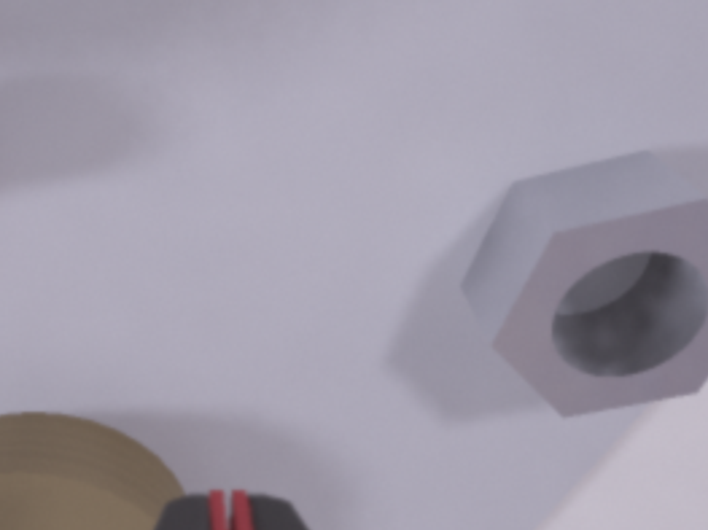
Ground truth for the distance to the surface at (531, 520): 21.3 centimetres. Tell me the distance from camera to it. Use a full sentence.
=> Relative to the camera, the surface at (531, 520) sits at a depth of 21.3 centimetres.
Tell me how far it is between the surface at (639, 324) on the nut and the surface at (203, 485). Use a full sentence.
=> Going straight from the surface at (639, 324) on the nut to the surface at (203, 485) covers 9.9 centimetres.
